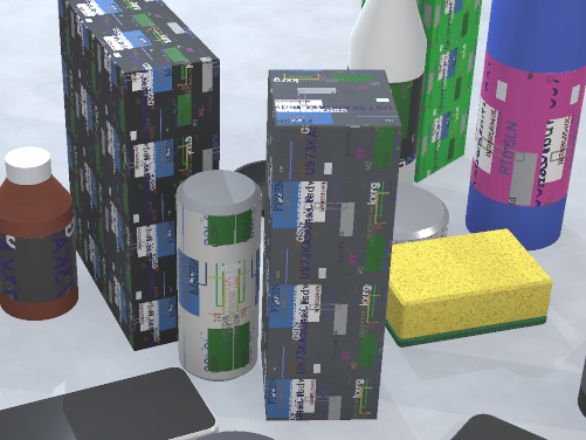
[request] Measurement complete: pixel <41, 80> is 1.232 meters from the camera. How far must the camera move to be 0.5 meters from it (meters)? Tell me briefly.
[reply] That comes to 0.732 meters.
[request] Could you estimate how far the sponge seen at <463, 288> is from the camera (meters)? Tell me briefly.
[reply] That's 0.878 meters.
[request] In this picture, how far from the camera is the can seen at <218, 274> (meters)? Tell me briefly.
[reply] That's 0.793 meters.
